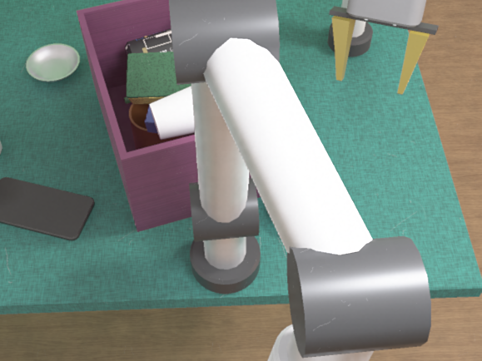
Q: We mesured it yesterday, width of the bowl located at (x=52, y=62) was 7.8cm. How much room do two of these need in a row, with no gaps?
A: 15.6cm
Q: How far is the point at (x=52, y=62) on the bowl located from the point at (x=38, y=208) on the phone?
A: around 27cm
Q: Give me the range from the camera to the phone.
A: around 86.6cm
